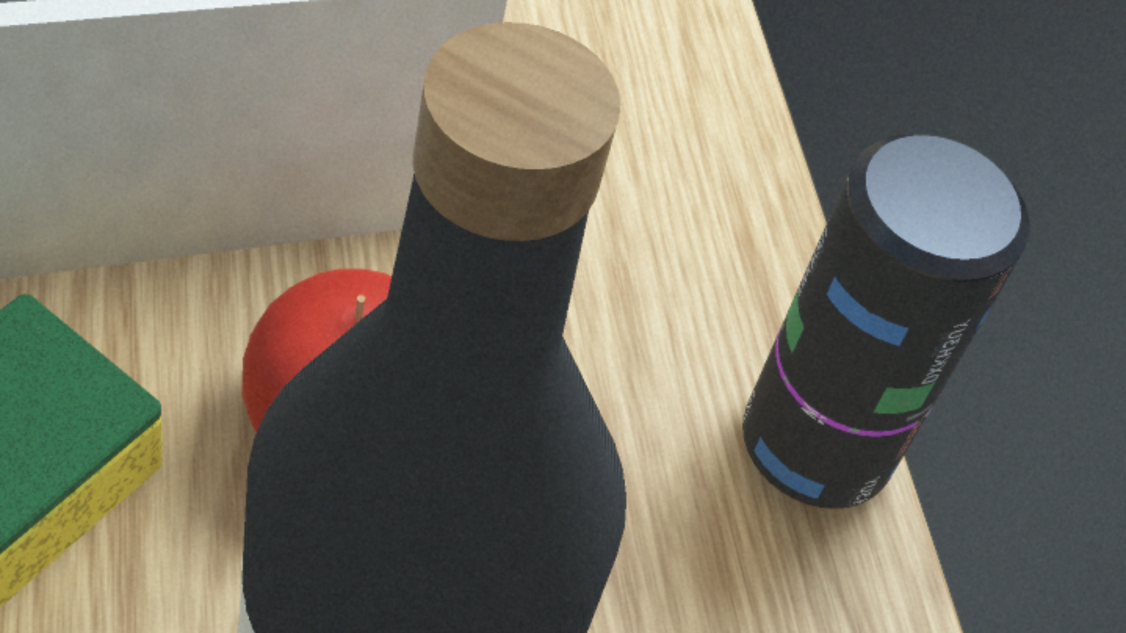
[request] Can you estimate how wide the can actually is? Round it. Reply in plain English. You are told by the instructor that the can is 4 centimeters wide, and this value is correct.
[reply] The width across the can works out to 4 centimeters.
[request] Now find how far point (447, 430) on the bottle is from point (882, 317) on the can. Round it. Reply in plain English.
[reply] The direct distance between point (882, 317) on the can and point (447, 430) on the bottle works out to 18 centimeters.
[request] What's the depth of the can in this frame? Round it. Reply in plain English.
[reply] The depth of the can is 39 centimeters.
